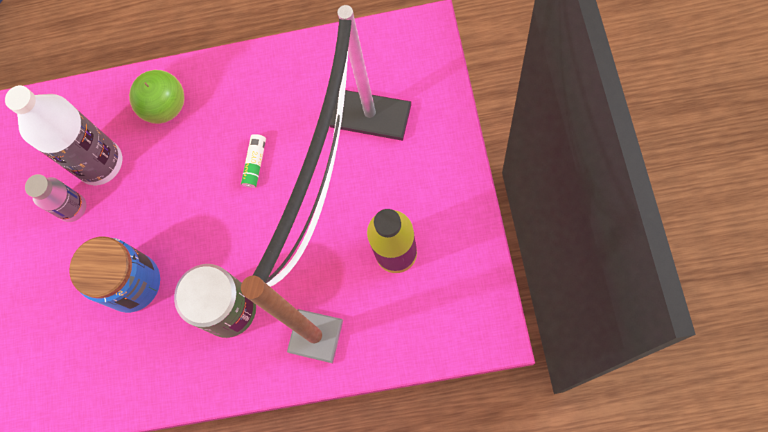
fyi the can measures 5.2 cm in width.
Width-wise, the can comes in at 5.2 cm.
